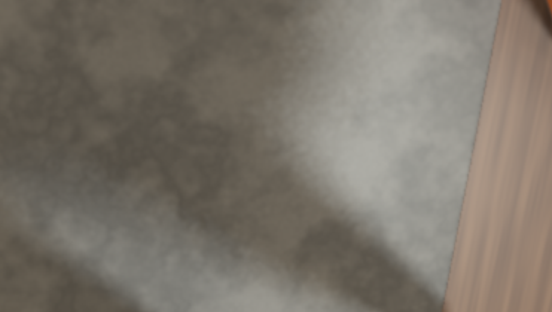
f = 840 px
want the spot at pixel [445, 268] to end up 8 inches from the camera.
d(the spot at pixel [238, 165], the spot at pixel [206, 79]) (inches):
0.6
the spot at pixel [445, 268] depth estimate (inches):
6.2
